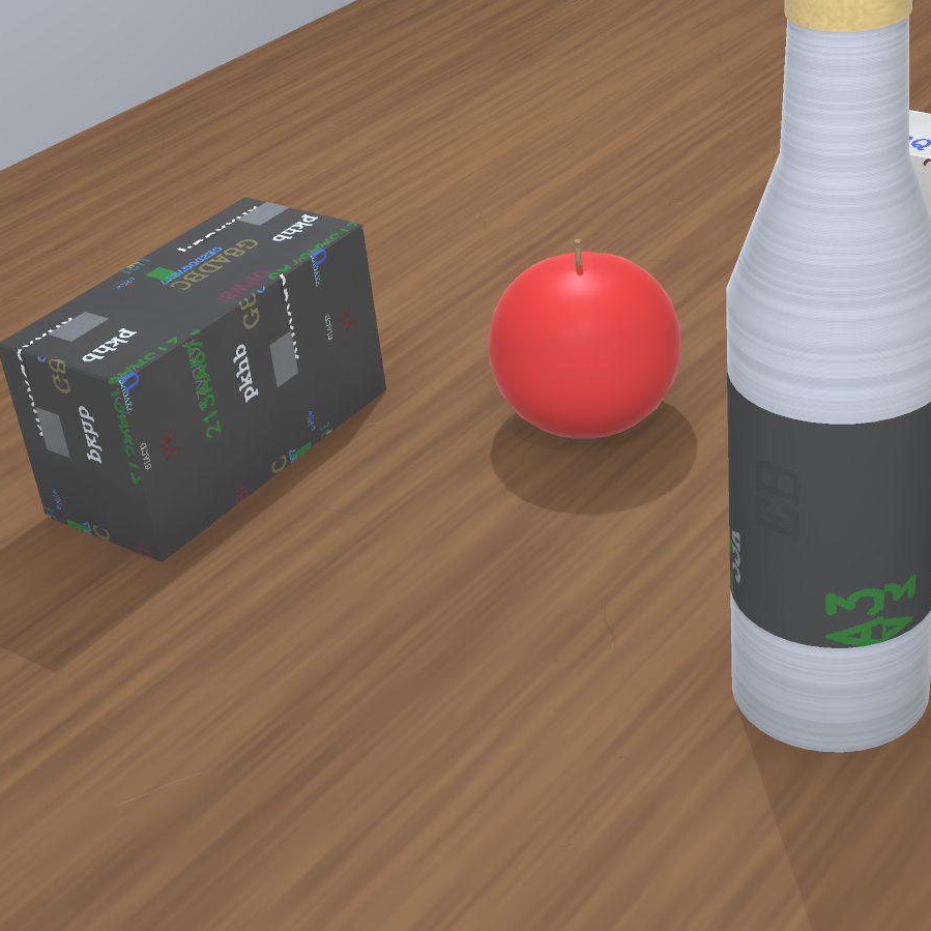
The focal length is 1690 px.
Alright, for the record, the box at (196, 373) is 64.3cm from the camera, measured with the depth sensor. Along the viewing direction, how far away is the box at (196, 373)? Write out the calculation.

Distance = 64.3 cm (given)
There's nothing to calculate: the depth is 64.3 cm.
